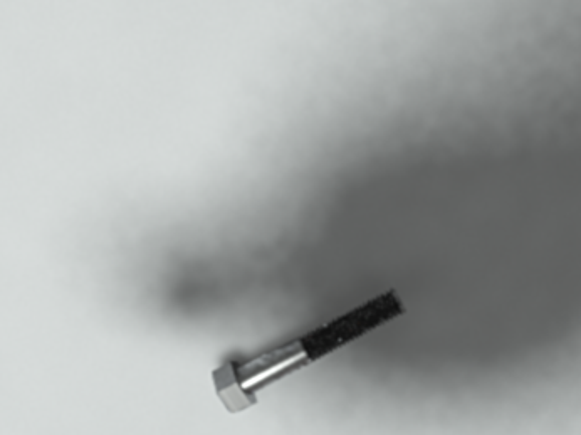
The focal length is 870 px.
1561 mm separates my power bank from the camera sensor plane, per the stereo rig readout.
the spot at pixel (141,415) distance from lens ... 180 mm
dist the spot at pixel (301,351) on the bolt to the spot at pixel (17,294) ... 58 mm
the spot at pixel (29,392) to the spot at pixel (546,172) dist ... 112 mm
